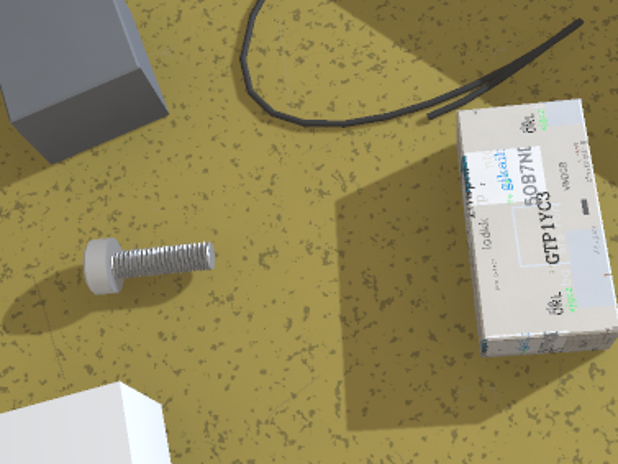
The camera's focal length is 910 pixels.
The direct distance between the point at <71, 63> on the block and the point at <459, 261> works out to 7 in.
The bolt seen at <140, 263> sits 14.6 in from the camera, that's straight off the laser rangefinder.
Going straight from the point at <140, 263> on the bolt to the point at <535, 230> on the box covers 6.2 in.
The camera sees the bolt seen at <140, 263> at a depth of 14.6 in.
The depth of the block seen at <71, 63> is 14.7 in.
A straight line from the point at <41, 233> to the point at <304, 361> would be 5.2 in long.
